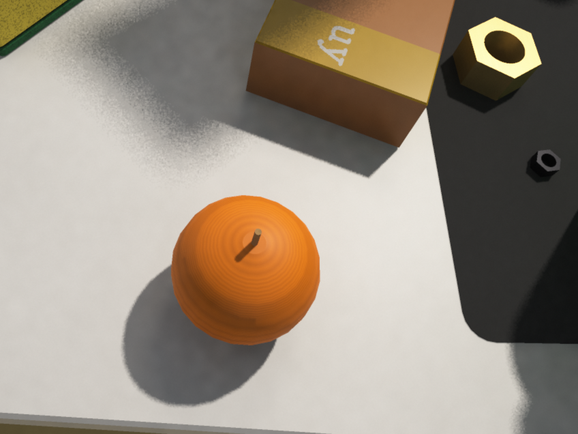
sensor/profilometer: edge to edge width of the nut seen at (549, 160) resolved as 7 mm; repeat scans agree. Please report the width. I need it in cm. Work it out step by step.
Real size = 0.7 cm (as stated)
No estimate is needed, so the answer is 0.7 cm.
